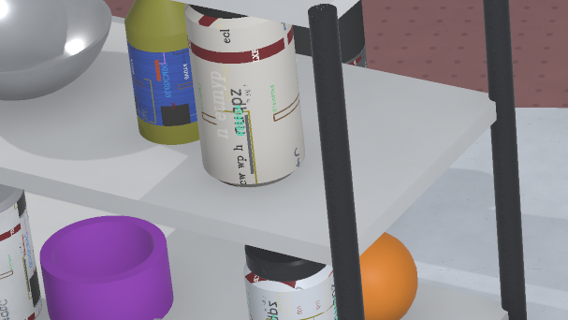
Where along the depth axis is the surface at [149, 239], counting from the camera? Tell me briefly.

The surface at [149, 239] sits 7.1 ft from the camera.

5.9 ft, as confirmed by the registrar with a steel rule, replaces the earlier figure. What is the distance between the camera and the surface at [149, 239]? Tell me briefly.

The camera is separated from the surface at [149, 239] by 5.9 ft.

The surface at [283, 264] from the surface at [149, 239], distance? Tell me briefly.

The distance from the surface at [283, 264] to the surface at [149, 239] is 0.7 ft.

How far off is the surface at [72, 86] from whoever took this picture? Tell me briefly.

In camera coordinates, the surface at [72, 86] has a depth of 5.7 ft.

